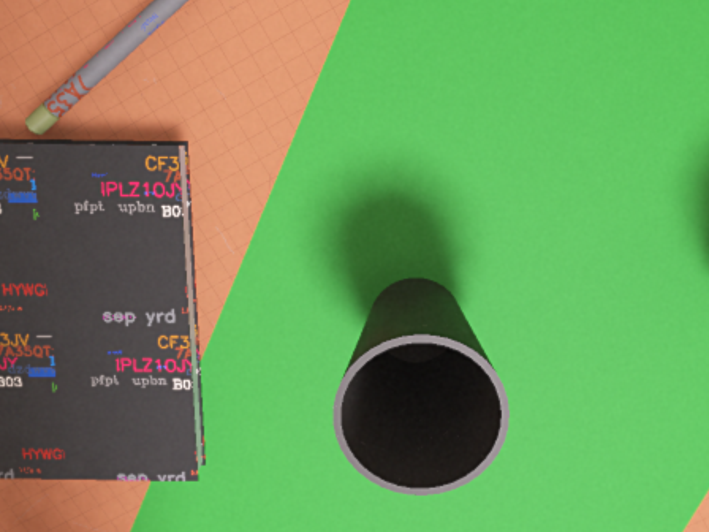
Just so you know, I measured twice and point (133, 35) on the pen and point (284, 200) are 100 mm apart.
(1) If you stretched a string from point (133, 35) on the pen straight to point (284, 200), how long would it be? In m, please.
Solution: 0.1
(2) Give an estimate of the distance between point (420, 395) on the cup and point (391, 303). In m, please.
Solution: 0.051
